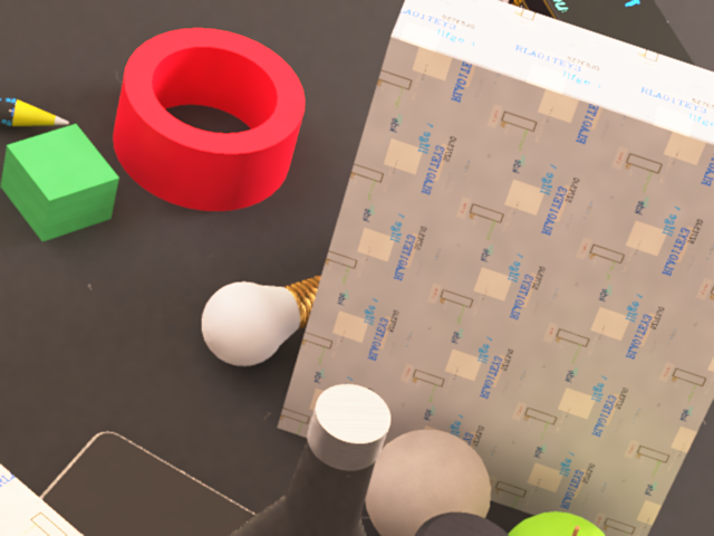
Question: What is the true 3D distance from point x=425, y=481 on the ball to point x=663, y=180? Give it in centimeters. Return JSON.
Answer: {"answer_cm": 21.3}

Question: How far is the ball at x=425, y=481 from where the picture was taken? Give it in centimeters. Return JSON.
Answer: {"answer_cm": 125.1}

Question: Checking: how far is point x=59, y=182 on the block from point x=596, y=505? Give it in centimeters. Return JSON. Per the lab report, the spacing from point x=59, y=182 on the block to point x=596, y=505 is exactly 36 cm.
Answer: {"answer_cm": 36}

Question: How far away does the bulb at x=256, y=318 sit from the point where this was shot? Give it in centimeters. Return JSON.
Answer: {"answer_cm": 135}

